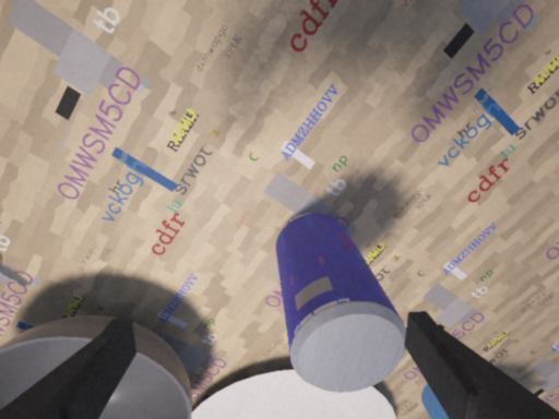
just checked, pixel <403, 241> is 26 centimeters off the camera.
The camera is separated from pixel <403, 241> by 26 centimeters.
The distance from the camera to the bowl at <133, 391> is 30 centimeters.
